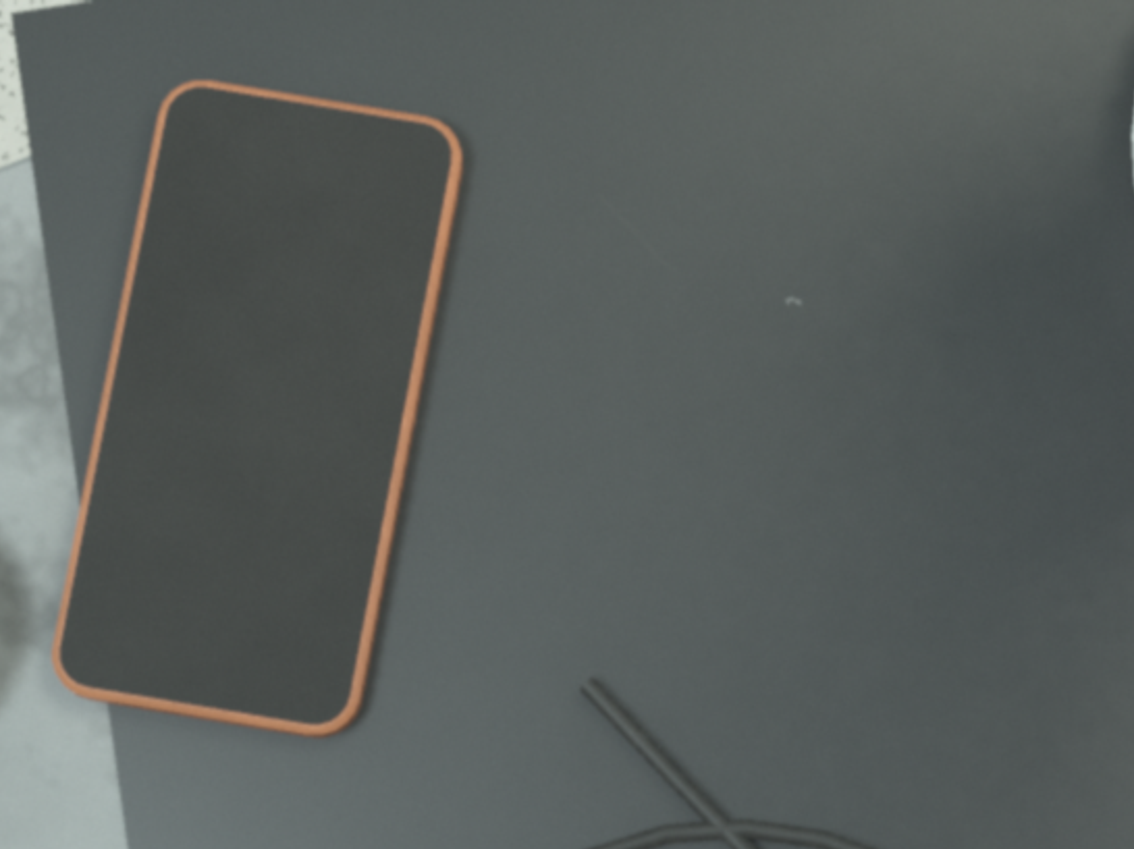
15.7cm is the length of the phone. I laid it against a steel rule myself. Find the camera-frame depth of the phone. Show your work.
Real size = 15.7 cm (as stated)
Opposite edges: (199, 716), (315, 100)
Apparent size = sqrt((315 - 199)^2 + (716 - 100)^2) = 627 px
Focal length: about 4560 px
Distance = focal length * real size / apparent size = 4560 * 15.7 / 627 = 114.2 cm
